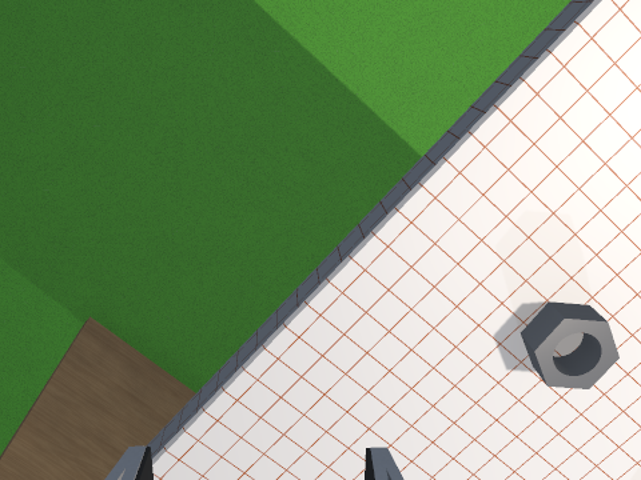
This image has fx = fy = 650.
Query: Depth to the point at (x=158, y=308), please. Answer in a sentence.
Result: I'd say 1282 millimetres.
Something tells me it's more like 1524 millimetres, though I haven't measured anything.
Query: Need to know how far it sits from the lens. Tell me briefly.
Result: About 1282 millimetres from the camera.
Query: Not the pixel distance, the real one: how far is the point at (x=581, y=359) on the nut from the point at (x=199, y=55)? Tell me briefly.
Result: About 943 millimetres, straight-line.
